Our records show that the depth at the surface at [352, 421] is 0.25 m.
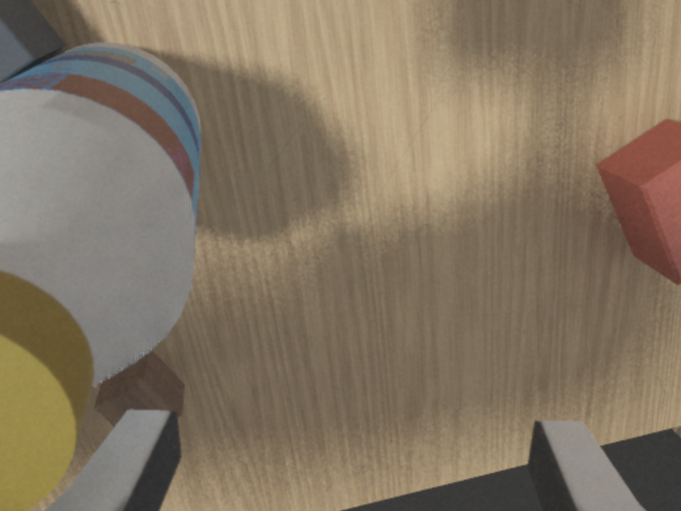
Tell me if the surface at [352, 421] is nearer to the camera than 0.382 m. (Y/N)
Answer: Y.
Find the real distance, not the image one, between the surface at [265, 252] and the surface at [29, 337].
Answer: 0.152 m.
